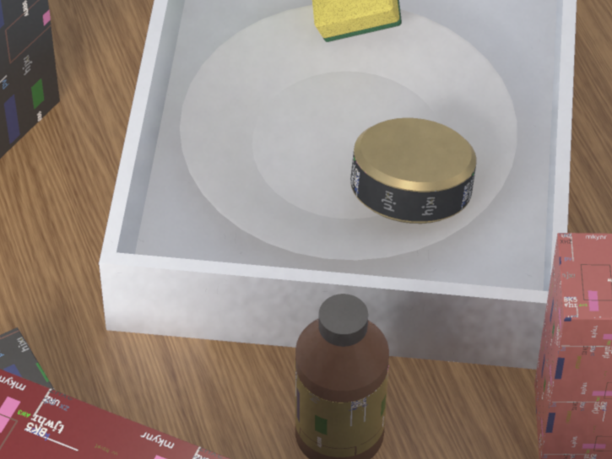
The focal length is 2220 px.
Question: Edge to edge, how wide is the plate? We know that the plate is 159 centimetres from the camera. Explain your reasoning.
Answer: Distance ≈ 159.0 cm (from the question)
Edges: (180, 125), (517, 141)
Size in pixels = √((517 - 180)² + (141 - 125)²) = 337 px
Physical size = distance × size in pixels / focal length = 159.0 × 337 / 2220 = 24.1 cm
